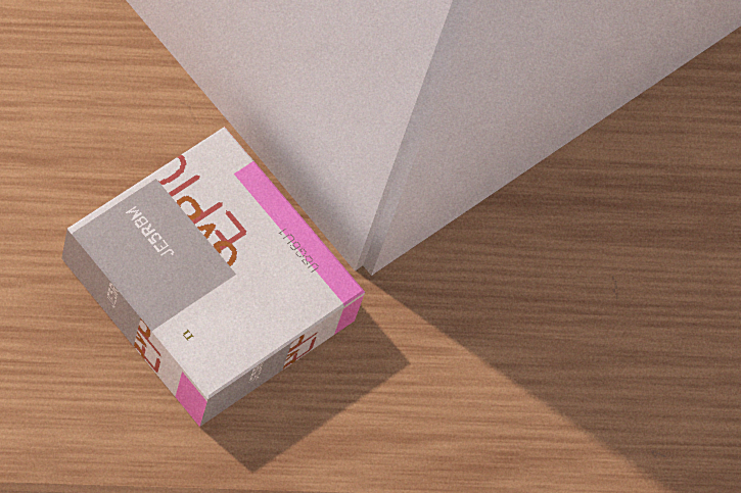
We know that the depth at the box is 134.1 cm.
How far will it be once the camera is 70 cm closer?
64.1 cm.

